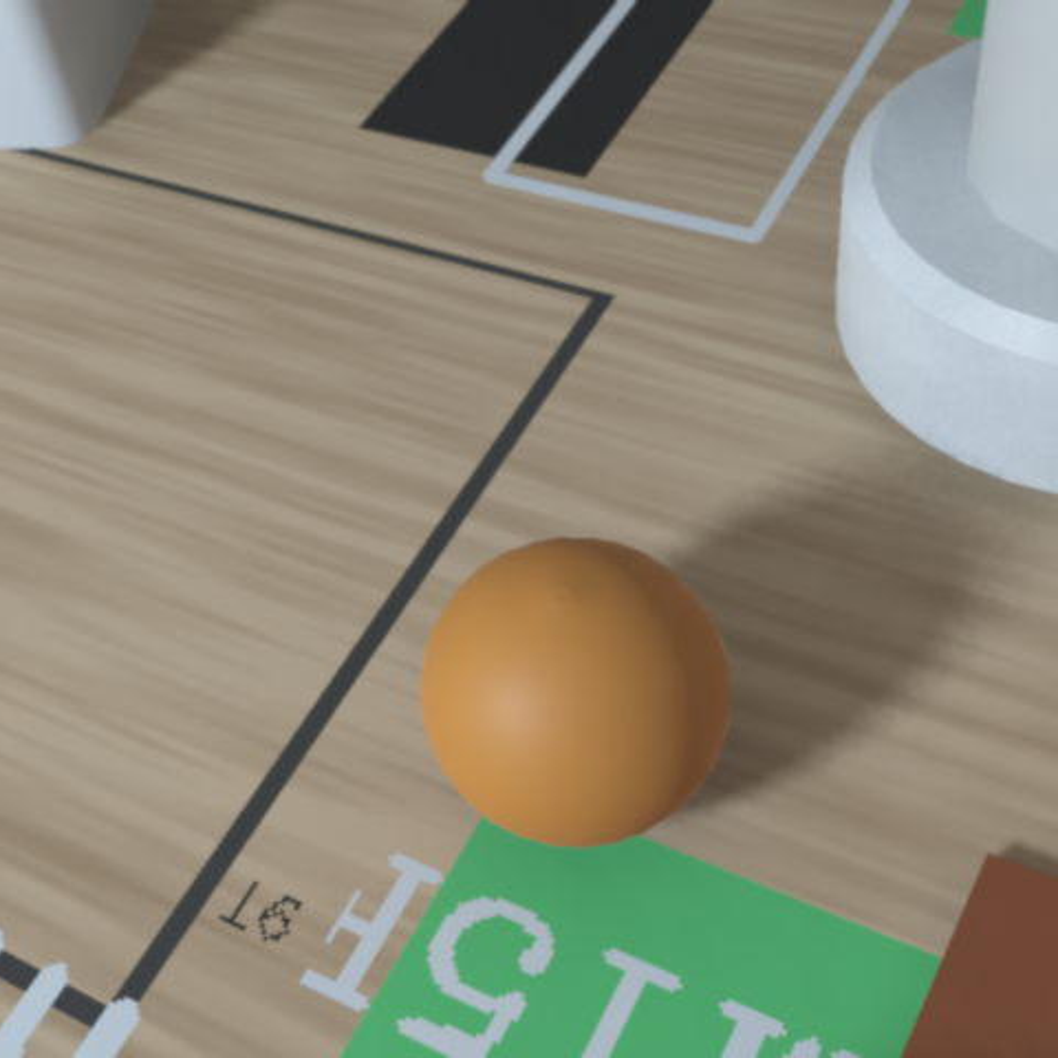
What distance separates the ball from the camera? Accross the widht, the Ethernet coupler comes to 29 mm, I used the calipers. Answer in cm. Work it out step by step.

Real size ~ 4.0 cm
Edges: (422, 683), (728, 701)
Size in the image = sqrt((728 - 422)**2 + (701 - 683)**2) = 307 px
Focal length ~ 1680 px
Depth = focal length * real size / size in the image = 1680 * 4.0 / 307 = 21.9 cm
